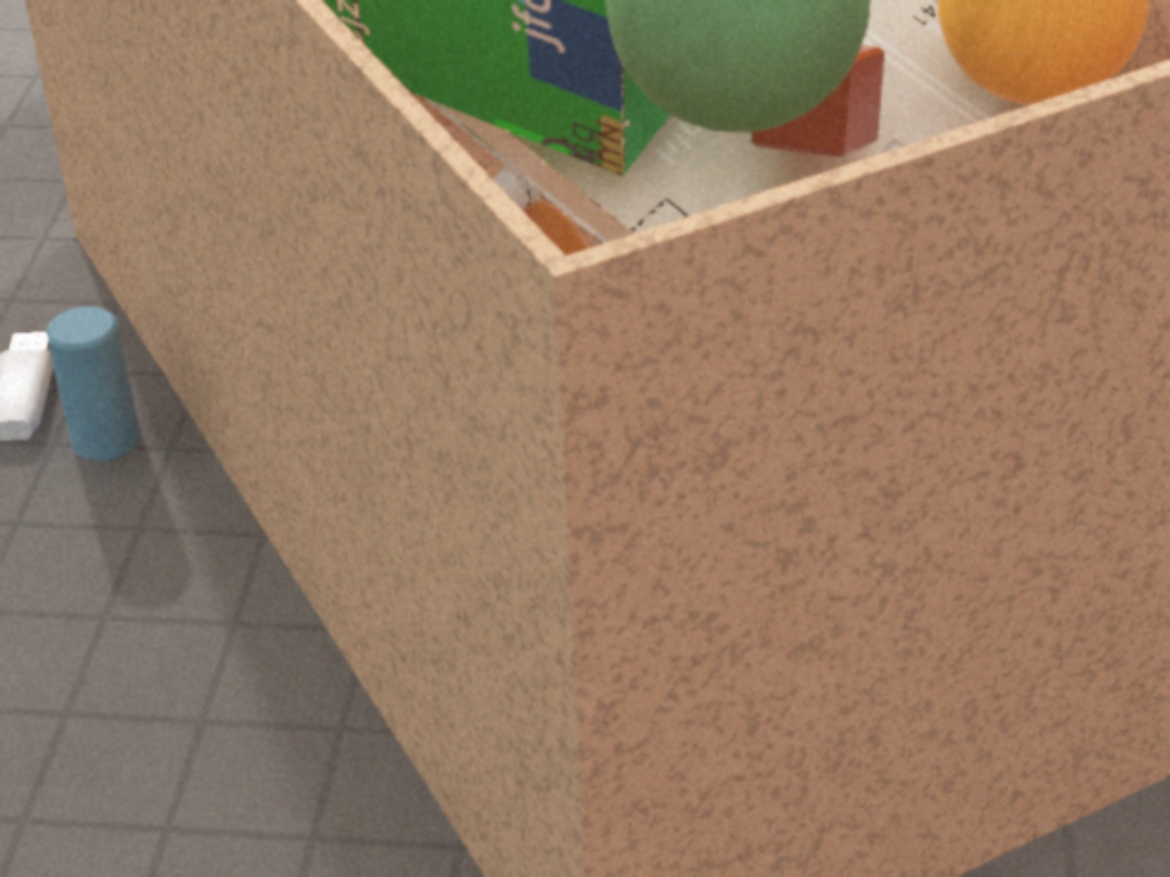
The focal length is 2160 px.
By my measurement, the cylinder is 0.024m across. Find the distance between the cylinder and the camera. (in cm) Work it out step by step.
Real size = 2.4 cm (as stated)
Endpoints: (59, 391), (127, 376)
Size in pixels = √((127 - 59)² + (391 - 376)²) = 70 px
Distance = focal length · real size / size in pixels = 2160 · 2.4 / 70 = 74.1 cm
